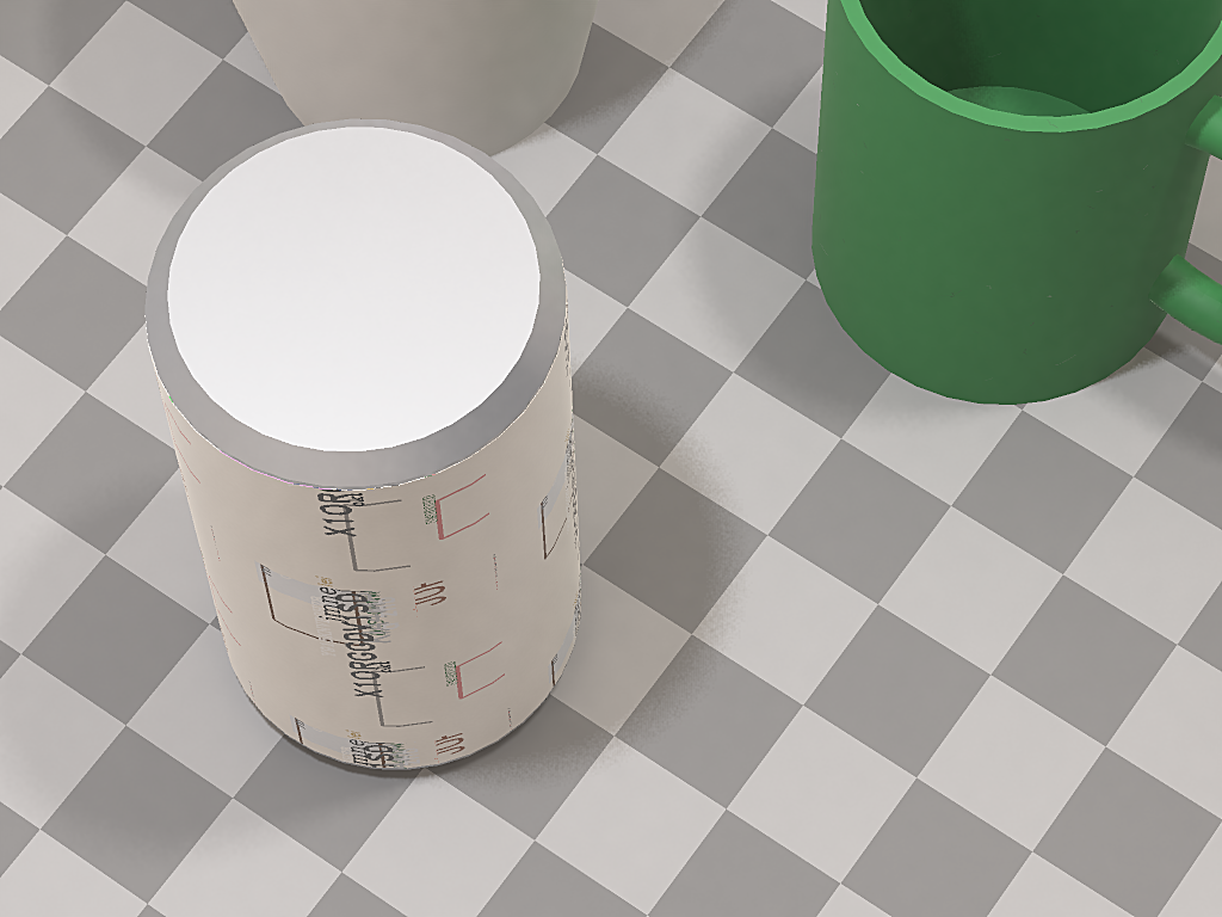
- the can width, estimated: 0.064 m
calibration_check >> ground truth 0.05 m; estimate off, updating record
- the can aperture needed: 0.05 m
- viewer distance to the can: 0.447 m
